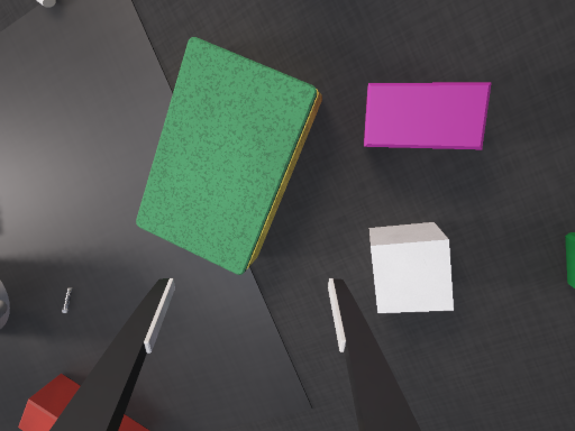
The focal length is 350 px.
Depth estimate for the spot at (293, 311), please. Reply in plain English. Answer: About 23.7 centimetres.
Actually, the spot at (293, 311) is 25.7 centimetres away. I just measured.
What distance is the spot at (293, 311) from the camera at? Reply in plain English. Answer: The answer is 25.7 centimetres.
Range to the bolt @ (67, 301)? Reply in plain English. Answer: 29.2 centimetres.
